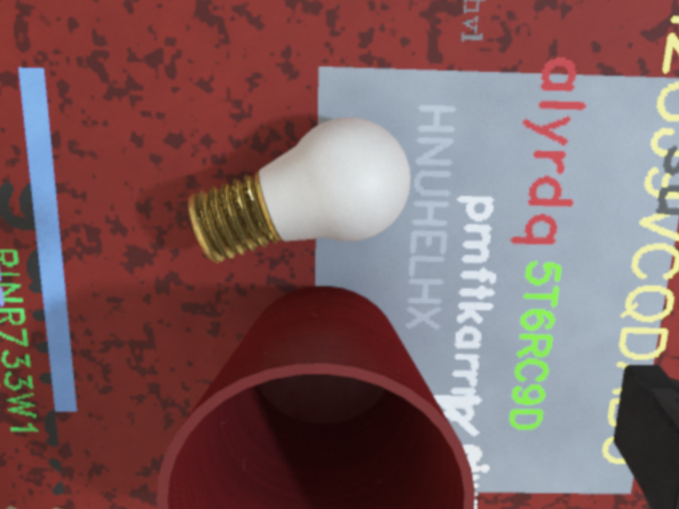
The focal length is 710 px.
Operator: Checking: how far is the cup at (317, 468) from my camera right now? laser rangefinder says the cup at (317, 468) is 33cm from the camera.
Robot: 33cm
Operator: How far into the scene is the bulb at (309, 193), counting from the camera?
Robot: 27.9cm
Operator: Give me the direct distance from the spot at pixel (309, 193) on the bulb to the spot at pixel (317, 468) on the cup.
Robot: 13.3cm
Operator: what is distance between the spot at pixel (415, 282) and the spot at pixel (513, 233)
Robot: 5.2cm
